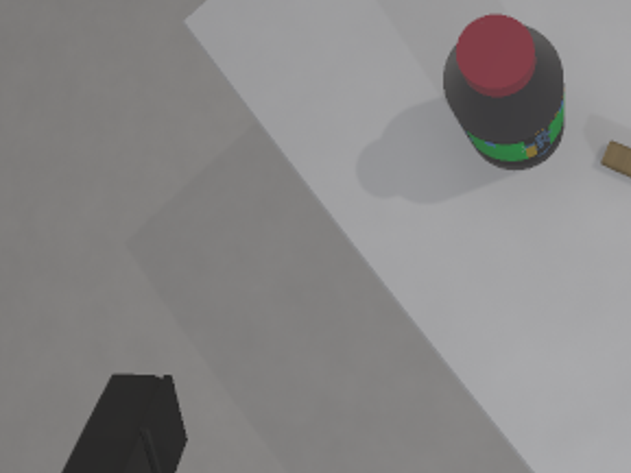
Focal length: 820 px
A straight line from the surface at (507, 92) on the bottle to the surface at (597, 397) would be 18 centimeters long.
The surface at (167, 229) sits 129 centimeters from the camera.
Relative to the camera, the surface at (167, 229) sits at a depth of 129 centimeters.
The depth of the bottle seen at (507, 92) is 30 centimeters.
